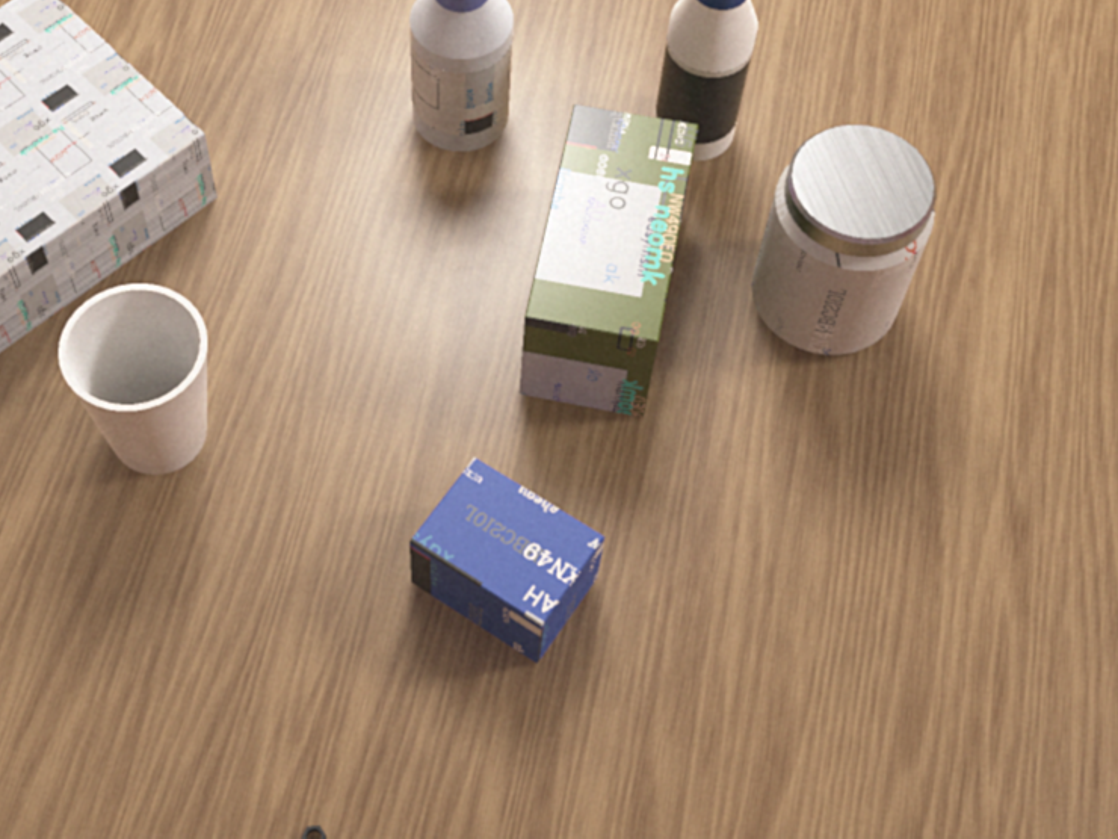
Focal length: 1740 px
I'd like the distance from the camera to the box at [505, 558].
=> Approximately 31.4 inches
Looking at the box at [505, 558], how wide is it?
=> Approximately 3.2 inches
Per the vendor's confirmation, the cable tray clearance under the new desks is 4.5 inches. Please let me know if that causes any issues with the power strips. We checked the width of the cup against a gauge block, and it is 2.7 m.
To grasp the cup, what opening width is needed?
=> It looks closer to 2.7 inches, so I'd double-check that 2.7 m.
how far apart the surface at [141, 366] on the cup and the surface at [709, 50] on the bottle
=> Approximately 13.1 inches
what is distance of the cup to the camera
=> Approximately 34.5 inches
